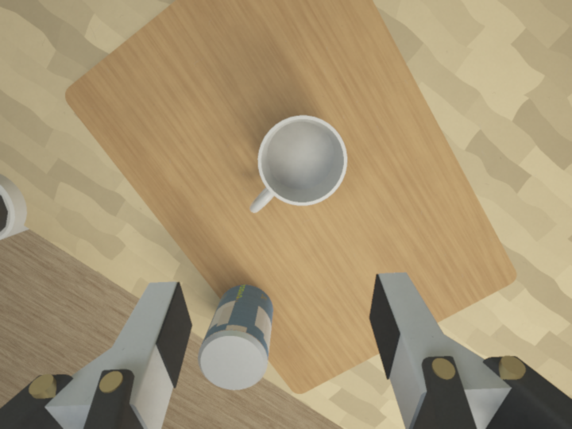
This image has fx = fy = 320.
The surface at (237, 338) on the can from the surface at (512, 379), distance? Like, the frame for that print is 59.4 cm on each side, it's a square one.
29.3 cm
